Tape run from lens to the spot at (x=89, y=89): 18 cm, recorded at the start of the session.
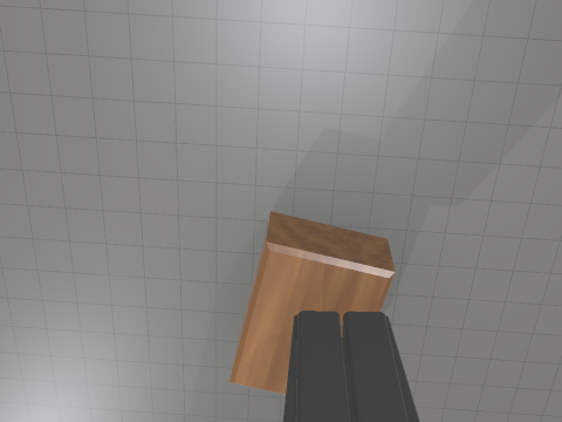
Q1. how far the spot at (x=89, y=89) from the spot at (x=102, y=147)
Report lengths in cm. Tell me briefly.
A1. The spot at (x=89, y=89) and the spot at (x=102, y=147) are 2 cm apart.

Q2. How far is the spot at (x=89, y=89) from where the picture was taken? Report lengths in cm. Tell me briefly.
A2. The distance from the camera to the spot at (x=89, y=89) is 18 cm.

